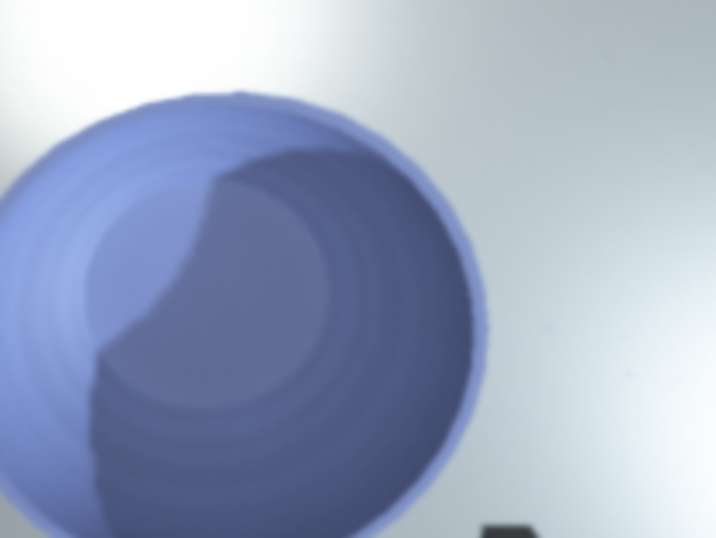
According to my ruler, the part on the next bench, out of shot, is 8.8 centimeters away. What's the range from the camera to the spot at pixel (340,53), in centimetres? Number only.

22

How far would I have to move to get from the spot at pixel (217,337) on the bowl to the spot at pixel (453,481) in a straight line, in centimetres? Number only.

8

